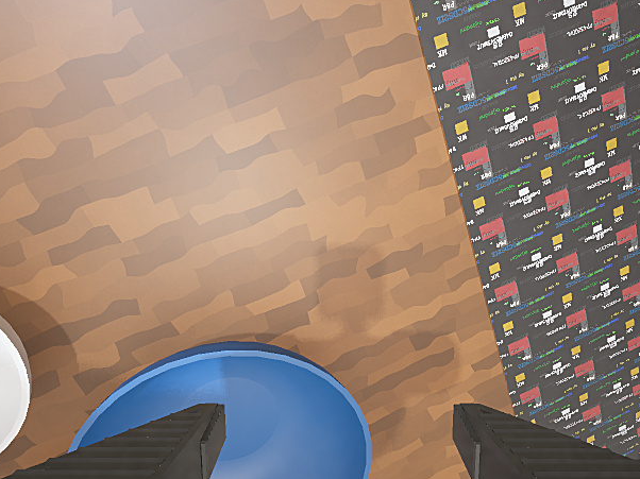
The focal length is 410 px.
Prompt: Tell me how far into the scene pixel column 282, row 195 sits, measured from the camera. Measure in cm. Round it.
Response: 22 cm

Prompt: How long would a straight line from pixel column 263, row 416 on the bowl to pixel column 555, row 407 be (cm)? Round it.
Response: 142 cm

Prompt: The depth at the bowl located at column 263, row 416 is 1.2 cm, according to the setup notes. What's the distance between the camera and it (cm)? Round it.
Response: About 25 cm, going by the photo. Is 1.2 cm a typo?

